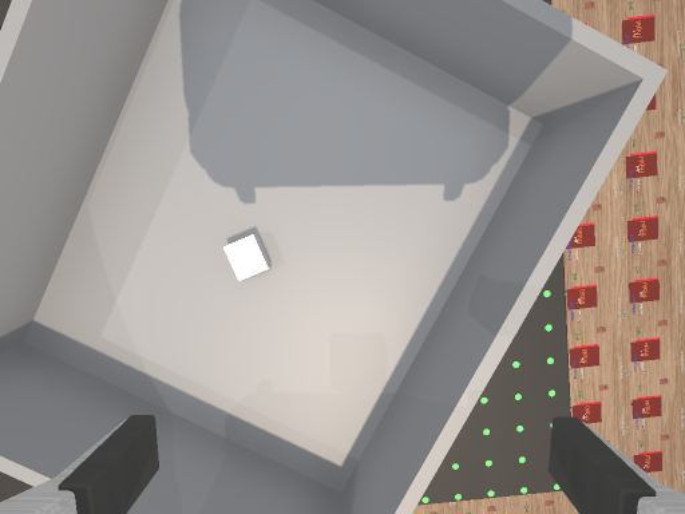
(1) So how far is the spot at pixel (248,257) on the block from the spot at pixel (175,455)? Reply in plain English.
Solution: About 13.1cm, straight-line.
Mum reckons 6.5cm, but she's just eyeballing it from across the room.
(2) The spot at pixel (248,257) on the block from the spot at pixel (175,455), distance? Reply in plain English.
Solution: About 13.1cm, straight-line.
